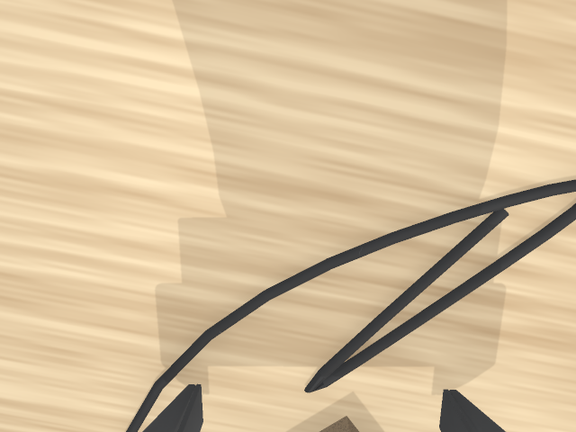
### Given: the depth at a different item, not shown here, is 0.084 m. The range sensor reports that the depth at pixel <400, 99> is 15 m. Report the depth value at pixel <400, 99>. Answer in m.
Roughly 0.129 m. The 15 m figure must have the wrong number or unit.

